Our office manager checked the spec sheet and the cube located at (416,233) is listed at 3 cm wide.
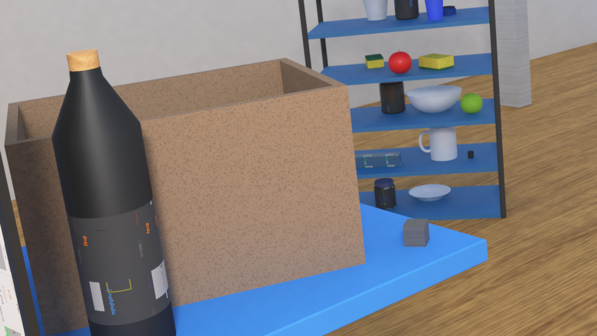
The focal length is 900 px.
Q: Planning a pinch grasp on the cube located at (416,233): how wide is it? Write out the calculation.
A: Real span ≈ 3.0 cm (given)
There's nothing to calculate: the width is 3.0 cm.
